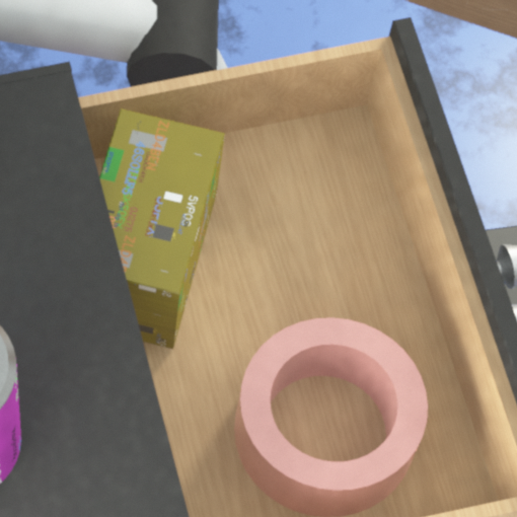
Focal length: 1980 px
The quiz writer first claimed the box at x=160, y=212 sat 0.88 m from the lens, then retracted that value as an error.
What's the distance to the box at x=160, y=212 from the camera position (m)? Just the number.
1.197
